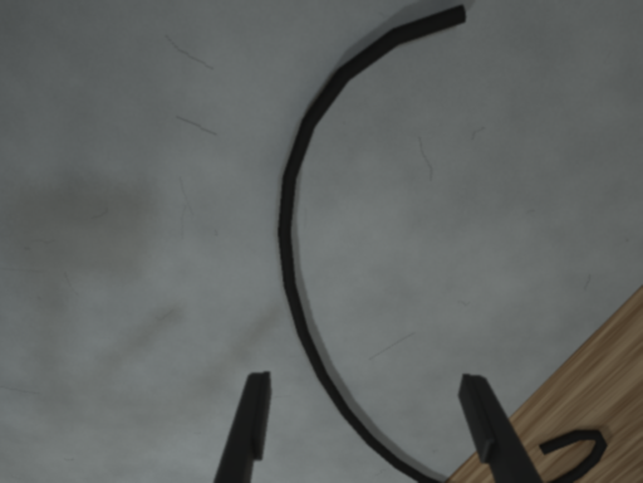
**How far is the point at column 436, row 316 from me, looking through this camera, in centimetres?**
23.1

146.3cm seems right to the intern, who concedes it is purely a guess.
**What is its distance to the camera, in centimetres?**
23.1

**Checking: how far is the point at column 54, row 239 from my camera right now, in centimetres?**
20.9

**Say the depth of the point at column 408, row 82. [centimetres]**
17.4

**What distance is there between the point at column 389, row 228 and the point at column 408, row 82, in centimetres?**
6.6

